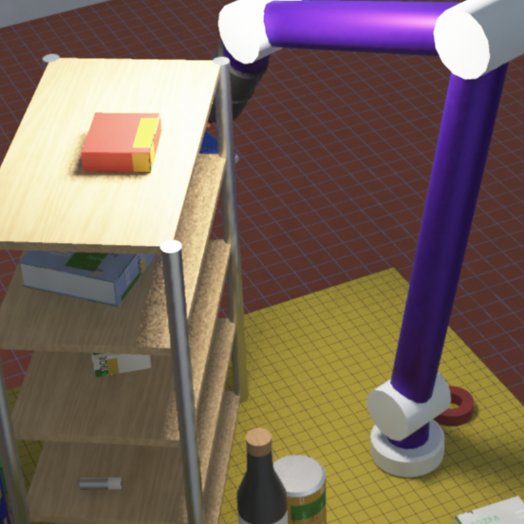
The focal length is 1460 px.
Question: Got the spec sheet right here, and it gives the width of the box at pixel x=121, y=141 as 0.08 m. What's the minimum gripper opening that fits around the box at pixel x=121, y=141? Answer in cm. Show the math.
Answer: Physical size = 8.0 cm, as given
No estimate is needed, so the answer is 8.0 cm.
